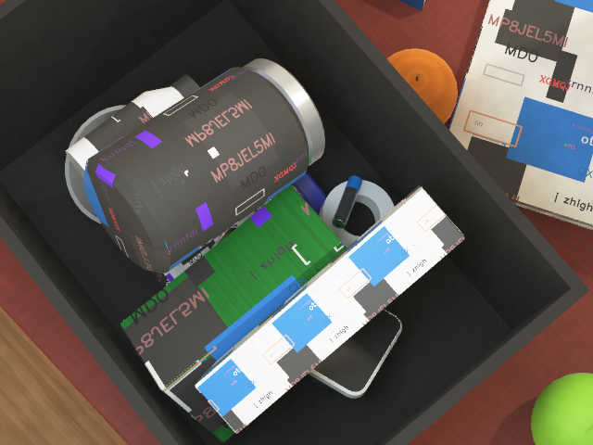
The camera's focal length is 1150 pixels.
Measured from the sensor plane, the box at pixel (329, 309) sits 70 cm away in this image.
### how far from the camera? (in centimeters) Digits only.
70

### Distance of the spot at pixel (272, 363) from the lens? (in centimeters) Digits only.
70.5

